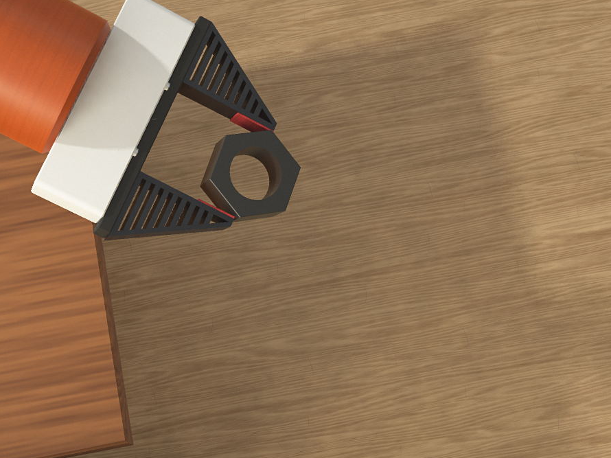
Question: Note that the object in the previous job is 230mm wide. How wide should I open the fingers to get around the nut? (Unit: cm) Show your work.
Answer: Depth ≈ 45.9 cm
Opposite edges: (215, 204), (286, 149)
Size in pixels = √((286 − 215)² + (204 − 149)²) = 90 px
Focal length ≈ 990 px
True size = depth × size in pixels / focal length = 45.9 × 90 / 990 = 4.2 cm
